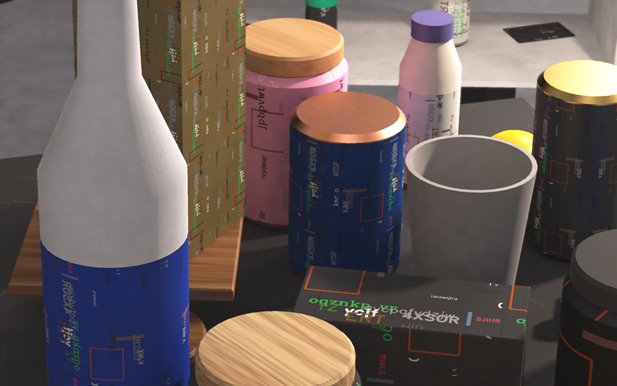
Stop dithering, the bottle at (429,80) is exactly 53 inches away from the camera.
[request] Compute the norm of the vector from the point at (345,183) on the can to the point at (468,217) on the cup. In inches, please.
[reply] 4.1 inches.
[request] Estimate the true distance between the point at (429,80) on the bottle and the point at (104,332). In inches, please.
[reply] 17.2 inches.
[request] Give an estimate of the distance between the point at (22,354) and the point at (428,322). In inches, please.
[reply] 10.2 inches.
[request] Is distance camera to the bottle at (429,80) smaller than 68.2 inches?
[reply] Yes.
